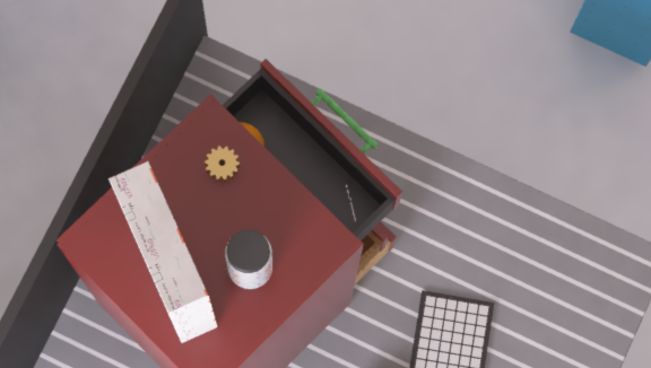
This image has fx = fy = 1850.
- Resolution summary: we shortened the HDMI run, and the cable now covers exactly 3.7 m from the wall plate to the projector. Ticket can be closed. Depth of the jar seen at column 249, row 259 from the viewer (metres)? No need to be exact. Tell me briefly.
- Maybe 2.6 m.
